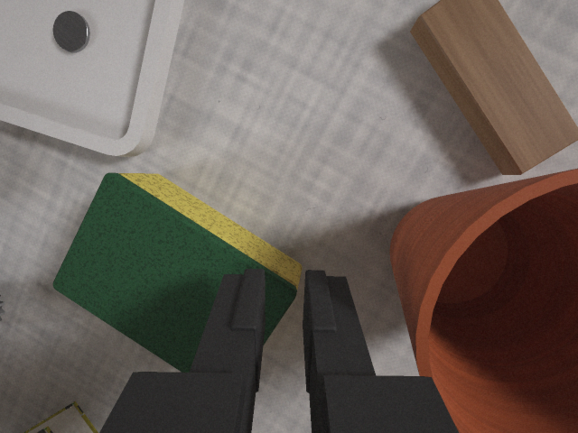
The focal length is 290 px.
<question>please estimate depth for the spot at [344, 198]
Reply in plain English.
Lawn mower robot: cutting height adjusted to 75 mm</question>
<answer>Close to 153 mm.</answer>
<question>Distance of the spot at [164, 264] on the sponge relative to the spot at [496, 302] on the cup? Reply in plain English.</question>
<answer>They're about 154 mm apart.</answer>
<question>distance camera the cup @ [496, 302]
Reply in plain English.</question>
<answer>Somewhere near 139 mm.</answer>
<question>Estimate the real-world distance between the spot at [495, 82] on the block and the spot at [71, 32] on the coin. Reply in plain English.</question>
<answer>approx 206 mm</answer>
